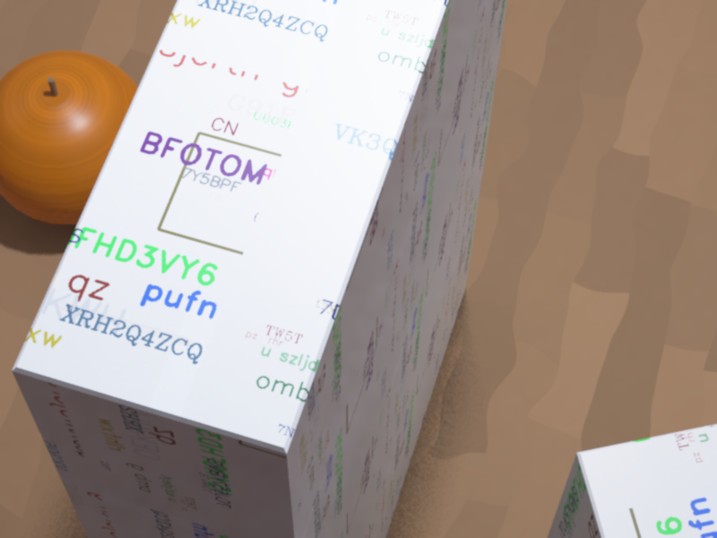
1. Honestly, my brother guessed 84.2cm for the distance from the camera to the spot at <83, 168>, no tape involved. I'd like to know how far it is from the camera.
about 64.7cm
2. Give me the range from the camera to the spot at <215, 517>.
about 37.2cm
